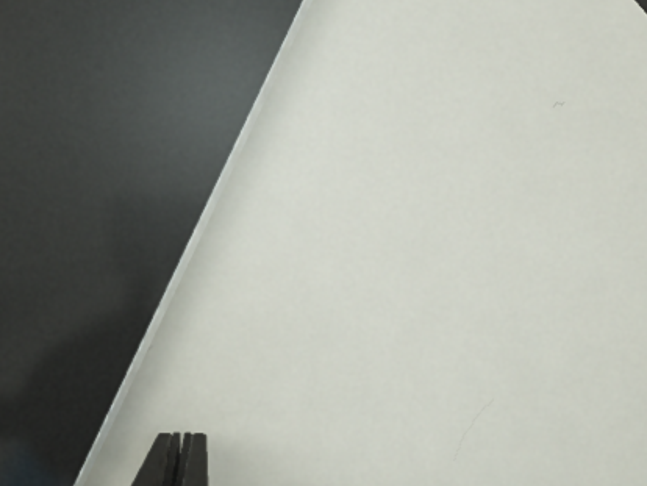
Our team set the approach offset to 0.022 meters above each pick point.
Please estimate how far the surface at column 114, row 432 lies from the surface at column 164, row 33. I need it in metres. approx. 0.089 m
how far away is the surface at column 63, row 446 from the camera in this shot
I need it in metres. approx. 0.099 m
